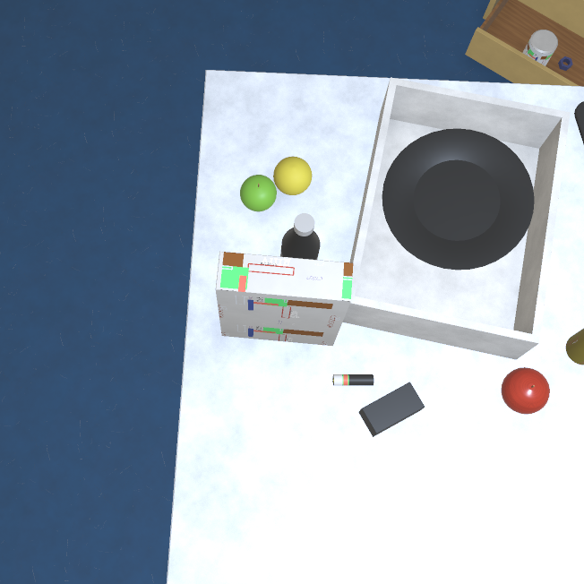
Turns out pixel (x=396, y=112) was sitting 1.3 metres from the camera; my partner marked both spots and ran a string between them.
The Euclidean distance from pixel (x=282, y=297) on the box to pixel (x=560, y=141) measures 0.5 metres.
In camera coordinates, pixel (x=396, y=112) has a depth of 1.3 metres.
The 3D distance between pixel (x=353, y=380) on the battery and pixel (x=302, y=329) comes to 0.1 metres.
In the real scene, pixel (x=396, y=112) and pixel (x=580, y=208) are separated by 0.3 metres, point to point.
